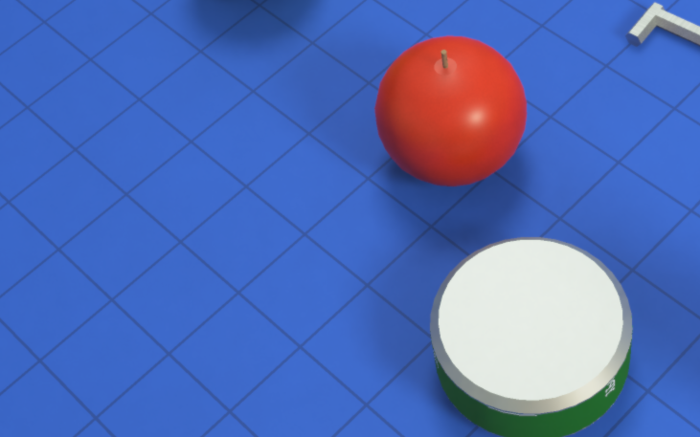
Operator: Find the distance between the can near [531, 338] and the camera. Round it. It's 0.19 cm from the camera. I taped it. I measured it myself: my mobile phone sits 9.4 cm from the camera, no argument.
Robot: That 0.19 cm doesn't fit this picture. I'd estimate 57 cm.
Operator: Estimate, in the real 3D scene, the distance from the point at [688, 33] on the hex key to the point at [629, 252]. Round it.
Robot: 13 cm.
